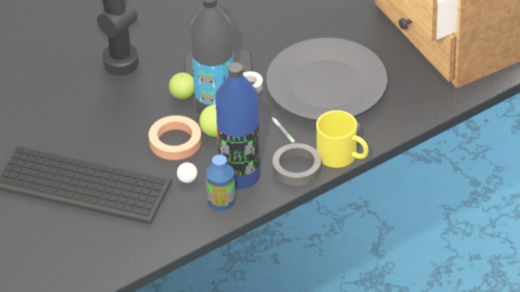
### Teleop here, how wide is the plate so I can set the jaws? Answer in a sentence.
Edge to edge, the plate spans 0.27 m.

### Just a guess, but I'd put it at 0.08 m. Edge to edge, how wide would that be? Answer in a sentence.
The true width of the plate is 0.27 m.

